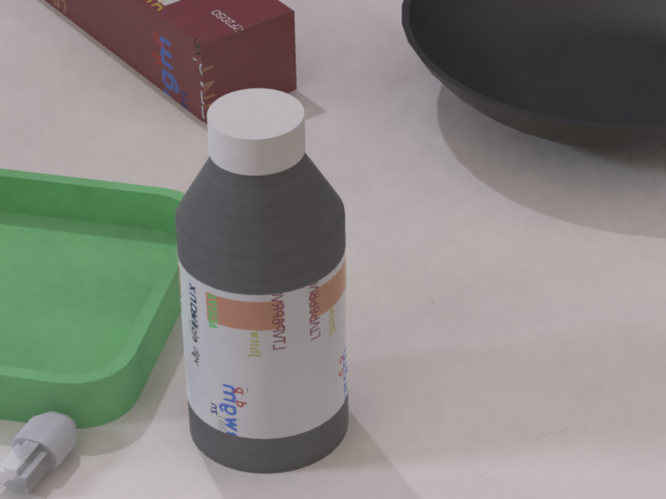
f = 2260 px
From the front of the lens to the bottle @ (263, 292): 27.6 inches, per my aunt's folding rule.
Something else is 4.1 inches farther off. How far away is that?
31.7 inches
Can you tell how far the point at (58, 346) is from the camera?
31.4 inches
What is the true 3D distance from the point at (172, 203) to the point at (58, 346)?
3.1 inches
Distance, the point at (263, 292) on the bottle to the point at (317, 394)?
1.9 inches
